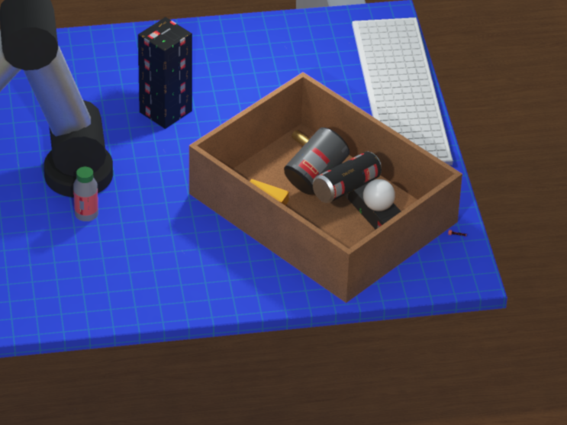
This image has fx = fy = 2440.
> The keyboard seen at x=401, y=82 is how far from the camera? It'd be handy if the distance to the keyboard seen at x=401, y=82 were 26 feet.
~15.6 feet.
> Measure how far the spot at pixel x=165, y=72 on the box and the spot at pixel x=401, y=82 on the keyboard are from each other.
~1.6 feet.
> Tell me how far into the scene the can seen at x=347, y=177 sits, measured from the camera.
~14.3 feet.
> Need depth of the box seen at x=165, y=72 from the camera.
~14.9 feet.
